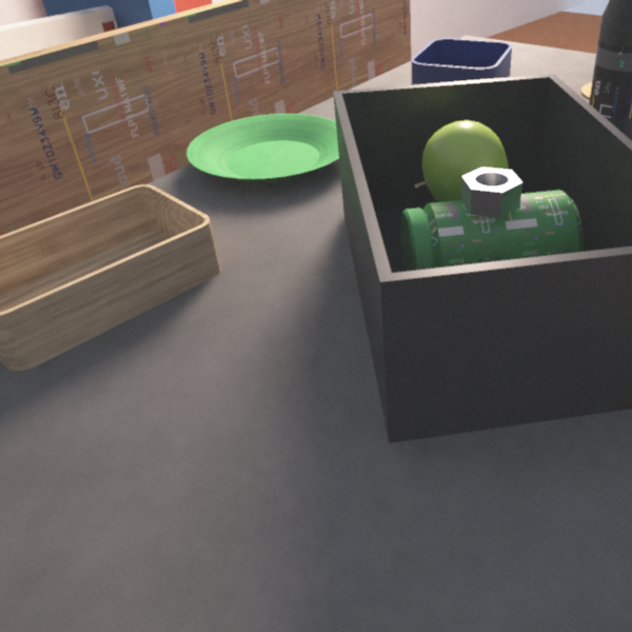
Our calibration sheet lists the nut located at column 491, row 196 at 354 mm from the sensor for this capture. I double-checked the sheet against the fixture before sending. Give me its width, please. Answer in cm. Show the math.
Depth ≈ 35.4 cm, as given
Edges: (461, 190), (520, 195)
Size in pixels = sqrt((520 - 461)^2 + (195 - 190)^2) = 59 px
Focal length ≈ 650 px
True size = depth * size in pixels / focal length = 35.4 * 59 / 650 = 3.2 cm
